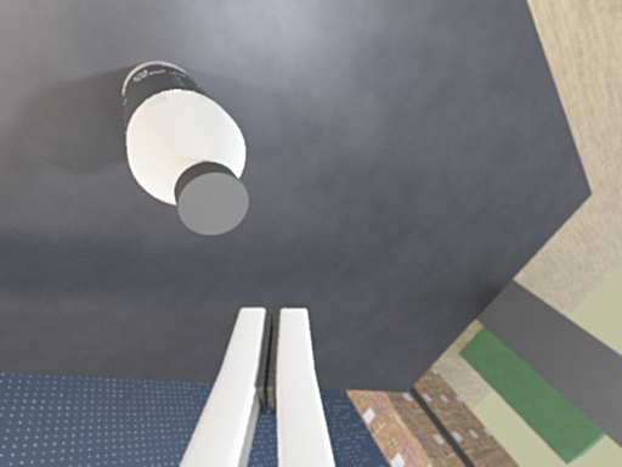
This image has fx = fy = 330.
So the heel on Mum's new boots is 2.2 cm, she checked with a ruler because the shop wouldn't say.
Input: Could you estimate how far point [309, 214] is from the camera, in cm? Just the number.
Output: 42.9
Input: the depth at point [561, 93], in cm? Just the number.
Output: 155.2
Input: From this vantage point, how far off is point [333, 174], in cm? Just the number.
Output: 41.3
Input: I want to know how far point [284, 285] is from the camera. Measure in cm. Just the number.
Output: 47.8
